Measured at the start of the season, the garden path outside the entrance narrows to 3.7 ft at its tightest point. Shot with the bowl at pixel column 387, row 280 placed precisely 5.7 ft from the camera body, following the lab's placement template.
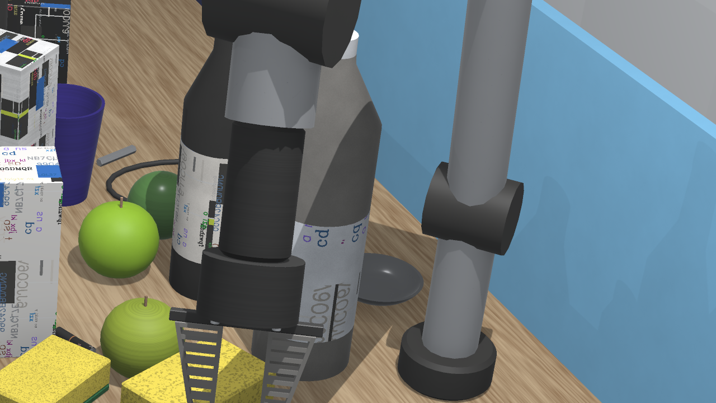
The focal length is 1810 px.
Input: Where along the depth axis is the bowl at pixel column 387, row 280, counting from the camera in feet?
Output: 5.7
